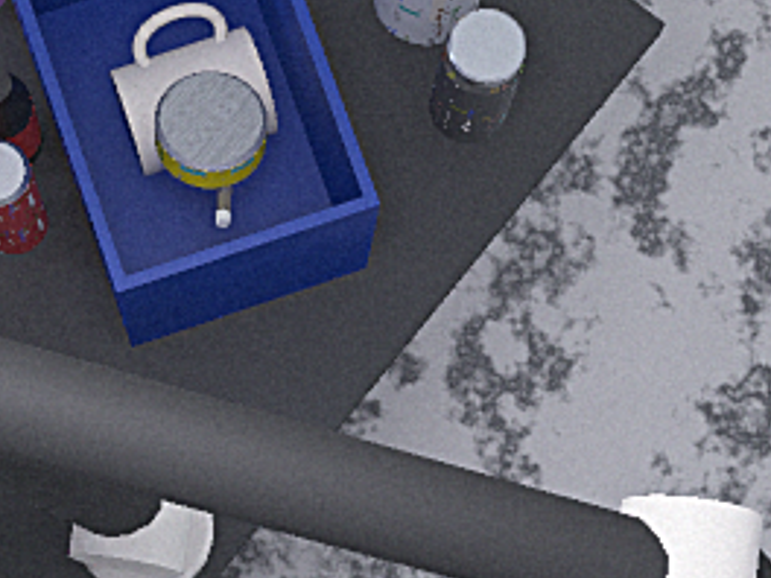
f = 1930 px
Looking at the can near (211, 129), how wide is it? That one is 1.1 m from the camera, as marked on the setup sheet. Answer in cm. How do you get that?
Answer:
Depth = 110.0 cm (from the question)
Endpoints: (156, 129), (267, 129)
Size in pixels = 267 - 156 = 111 px
True size = depth × size in pixels / focal length = 110.0 × 111 / 1930 = 6.3 cm
